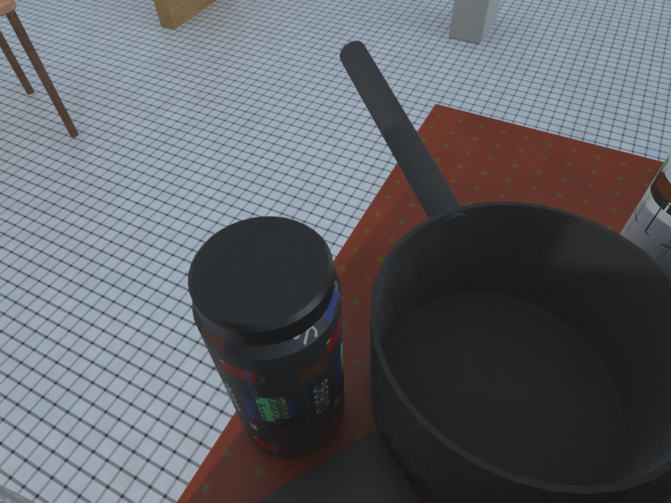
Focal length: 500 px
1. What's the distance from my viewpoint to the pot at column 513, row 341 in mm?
351 mm
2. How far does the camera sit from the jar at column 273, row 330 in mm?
193 mm
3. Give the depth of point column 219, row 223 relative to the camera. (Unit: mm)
1457 mm
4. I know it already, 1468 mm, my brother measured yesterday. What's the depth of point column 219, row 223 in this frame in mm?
1468 mm
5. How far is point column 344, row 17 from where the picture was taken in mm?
2269 mm
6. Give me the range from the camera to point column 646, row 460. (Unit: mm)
257 mm
